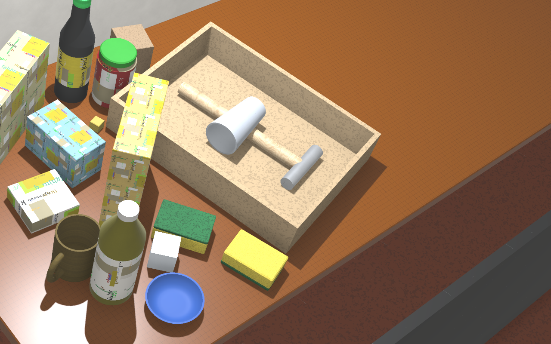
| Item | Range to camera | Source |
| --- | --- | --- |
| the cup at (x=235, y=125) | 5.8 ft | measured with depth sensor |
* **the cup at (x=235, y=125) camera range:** 5.8 ft
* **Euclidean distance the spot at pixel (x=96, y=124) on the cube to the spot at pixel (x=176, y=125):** 0.5 ft
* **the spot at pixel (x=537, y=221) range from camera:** 5.5 ft
